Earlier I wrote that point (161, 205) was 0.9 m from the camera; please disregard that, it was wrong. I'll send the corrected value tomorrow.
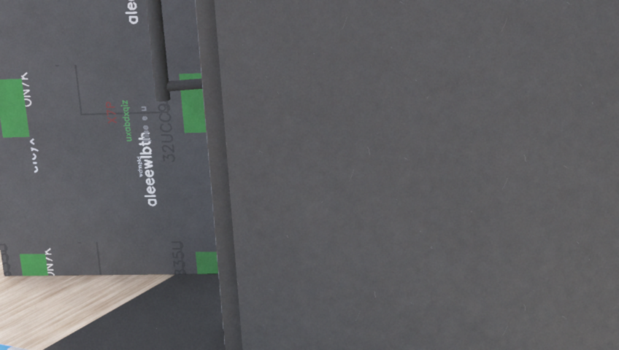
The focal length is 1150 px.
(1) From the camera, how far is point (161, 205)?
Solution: About 1.033 m.
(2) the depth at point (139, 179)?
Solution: About 1.027 m.
